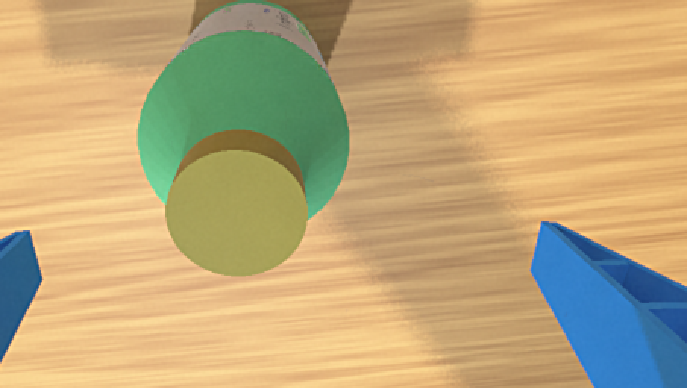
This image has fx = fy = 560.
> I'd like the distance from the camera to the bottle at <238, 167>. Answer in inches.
about 4.4 inches
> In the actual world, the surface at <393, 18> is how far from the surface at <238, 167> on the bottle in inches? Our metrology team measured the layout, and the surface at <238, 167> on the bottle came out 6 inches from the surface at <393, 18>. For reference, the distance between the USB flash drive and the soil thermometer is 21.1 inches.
6 inches
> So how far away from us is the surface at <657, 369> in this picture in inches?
about 3.4 inches
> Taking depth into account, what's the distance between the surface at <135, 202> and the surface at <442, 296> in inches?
about 6.6 inches
